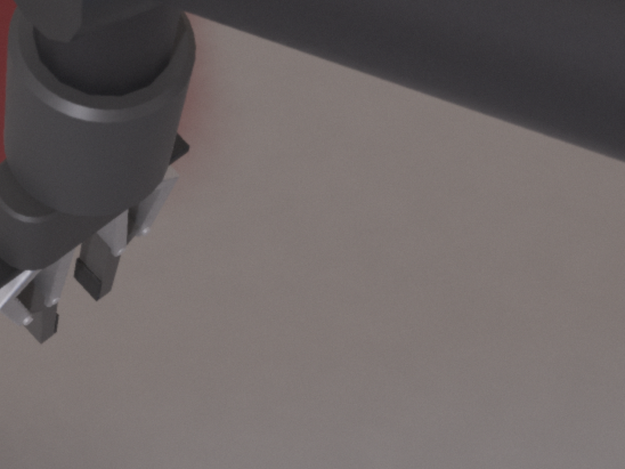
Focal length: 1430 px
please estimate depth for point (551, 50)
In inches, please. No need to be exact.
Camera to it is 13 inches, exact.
13 inches.
